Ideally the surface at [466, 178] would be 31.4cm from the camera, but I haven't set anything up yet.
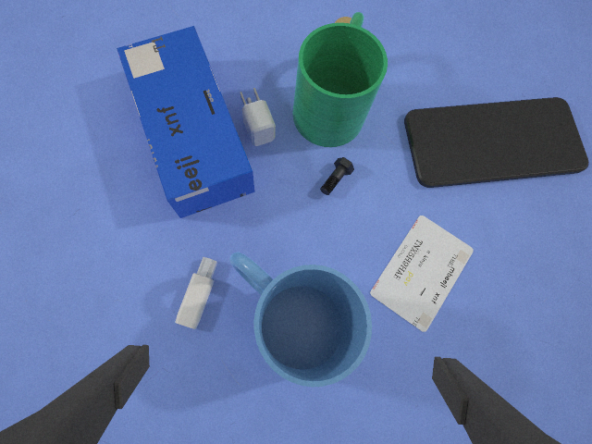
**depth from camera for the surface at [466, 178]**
35.5cm

